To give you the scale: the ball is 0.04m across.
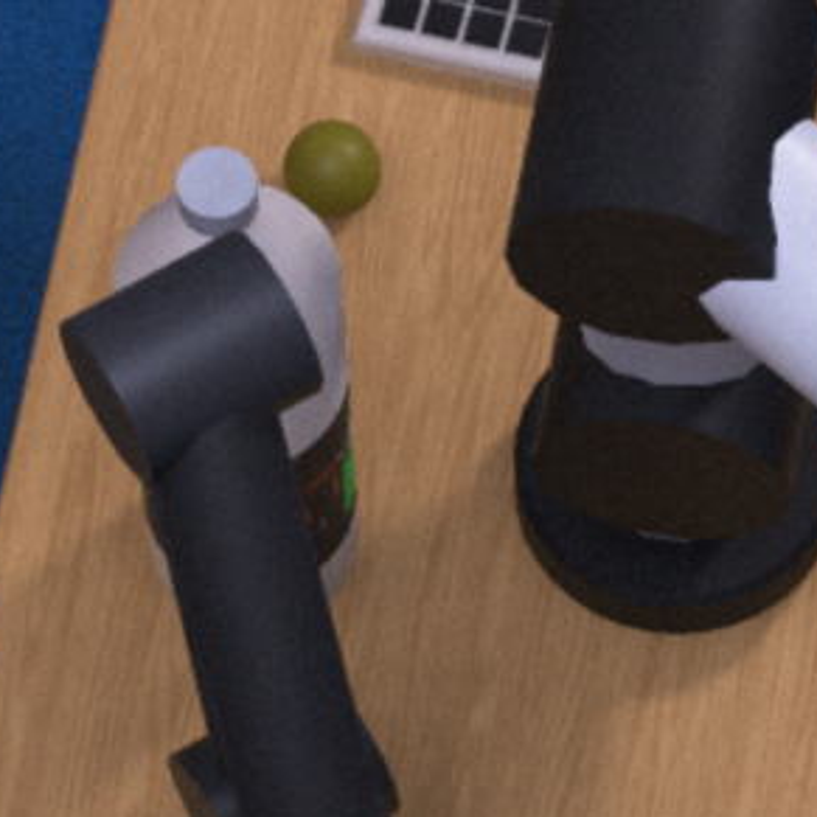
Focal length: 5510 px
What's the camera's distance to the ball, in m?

2.31m

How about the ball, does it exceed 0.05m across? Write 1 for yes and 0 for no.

0

